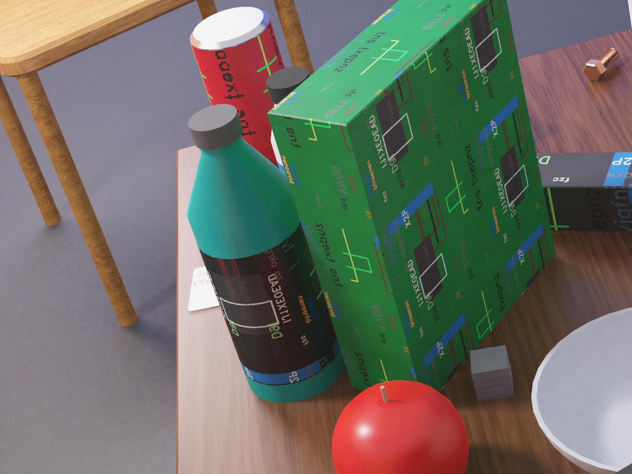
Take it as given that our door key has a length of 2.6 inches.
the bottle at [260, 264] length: 7.9 inches.
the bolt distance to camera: 44.4 inches.
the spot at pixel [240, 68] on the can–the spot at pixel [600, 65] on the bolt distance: 11.4 inches.
